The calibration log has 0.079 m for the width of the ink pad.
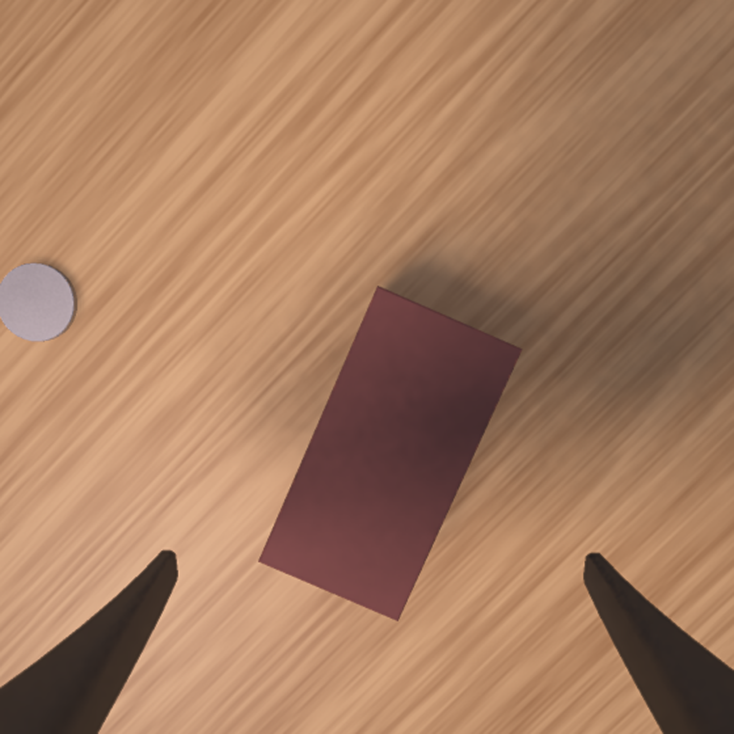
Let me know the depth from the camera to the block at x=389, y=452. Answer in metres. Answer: 0.126 m.
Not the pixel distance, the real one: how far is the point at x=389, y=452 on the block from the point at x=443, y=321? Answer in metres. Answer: 0.032 m.
